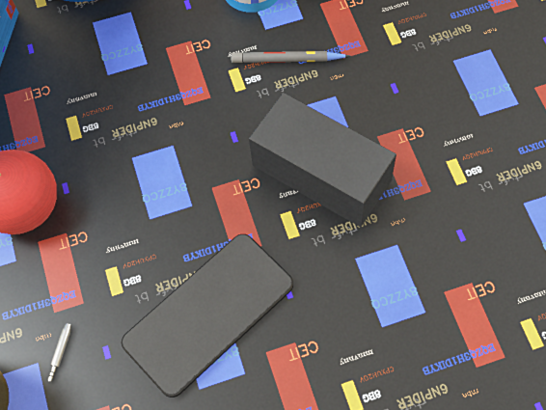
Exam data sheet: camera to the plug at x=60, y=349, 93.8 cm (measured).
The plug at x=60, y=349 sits 93.8 cm from the camera.
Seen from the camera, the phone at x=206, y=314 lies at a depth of 94.6 cm.
